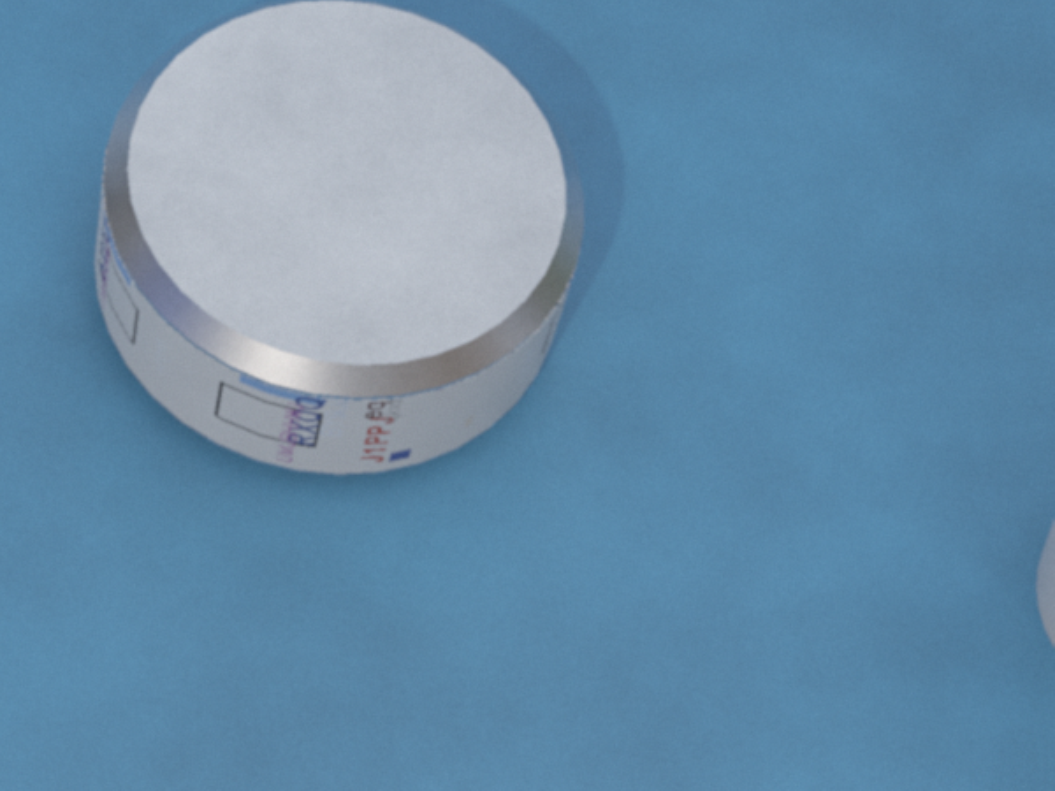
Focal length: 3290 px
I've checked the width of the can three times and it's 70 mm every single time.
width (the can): 70 mm
